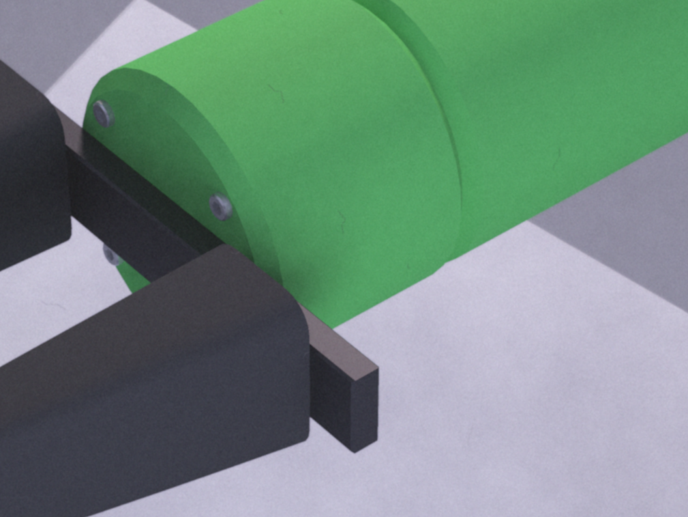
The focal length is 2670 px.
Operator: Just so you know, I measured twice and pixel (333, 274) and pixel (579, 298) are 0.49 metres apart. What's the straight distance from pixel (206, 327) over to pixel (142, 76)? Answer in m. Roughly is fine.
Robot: Taking depth into account, pixel (206, 327) and pixel (142, 76) are 0.07 metres apart.
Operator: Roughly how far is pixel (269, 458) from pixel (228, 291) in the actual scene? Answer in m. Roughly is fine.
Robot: A straight line from pixel (269, 458) to pixel (228, 291) would be 0.47 metres long.
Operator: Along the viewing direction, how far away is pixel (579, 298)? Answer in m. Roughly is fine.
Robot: Along the camera's viewing axis, pixel (579, 298) is 1.05 metres out.
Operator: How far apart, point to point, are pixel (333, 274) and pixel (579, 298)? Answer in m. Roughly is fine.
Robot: Taking depth into account, pixel (333, 274) and pixel (579, 298) are 0.49 metres apart.
